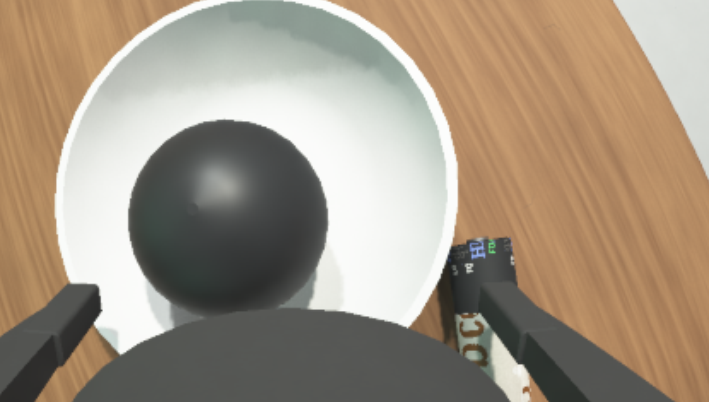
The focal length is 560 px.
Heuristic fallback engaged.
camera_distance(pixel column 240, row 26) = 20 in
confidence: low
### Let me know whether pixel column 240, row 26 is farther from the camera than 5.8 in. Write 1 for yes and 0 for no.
1

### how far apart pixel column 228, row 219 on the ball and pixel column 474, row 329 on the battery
Somewhere around 3.2 in.

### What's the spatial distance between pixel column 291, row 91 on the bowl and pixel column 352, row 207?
I'd say 1.8 in.

